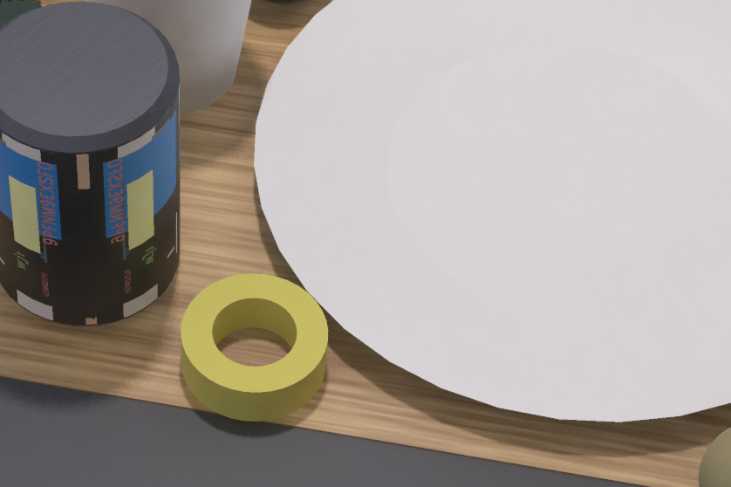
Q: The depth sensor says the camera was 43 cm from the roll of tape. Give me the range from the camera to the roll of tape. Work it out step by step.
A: Distance from the camera ≈ 43.0 cm (given)
Answer: 43.0 cm
